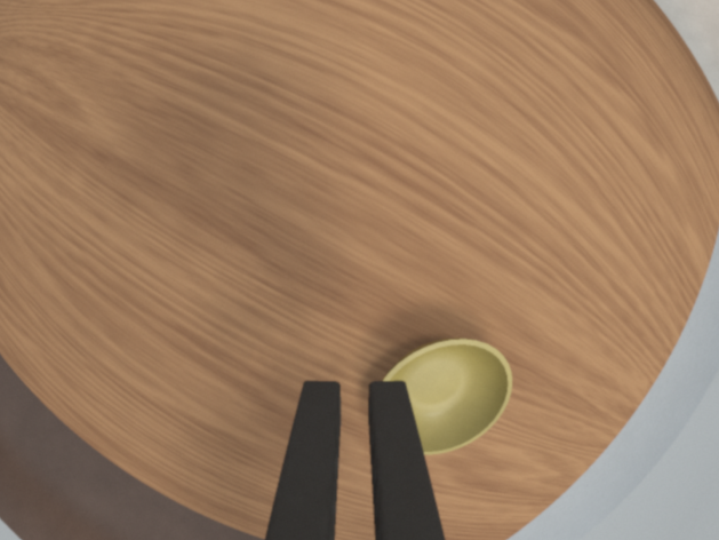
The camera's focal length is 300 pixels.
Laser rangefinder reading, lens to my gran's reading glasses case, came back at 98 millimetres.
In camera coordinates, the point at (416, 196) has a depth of 159 millimetres.
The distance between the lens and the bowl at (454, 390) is 184 millimetres.
